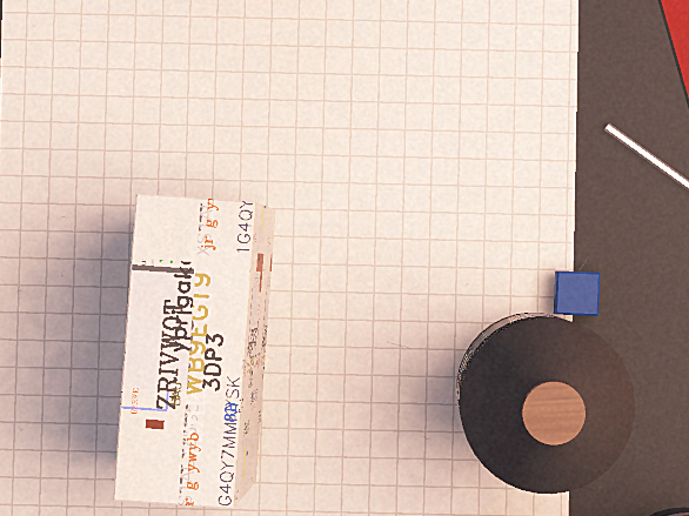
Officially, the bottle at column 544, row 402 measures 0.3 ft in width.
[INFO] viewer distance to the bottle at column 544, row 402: 4.9 ft
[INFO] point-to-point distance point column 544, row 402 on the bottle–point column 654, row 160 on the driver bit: 1.2 ft
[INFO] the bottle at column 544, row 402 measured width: 0.3 ft
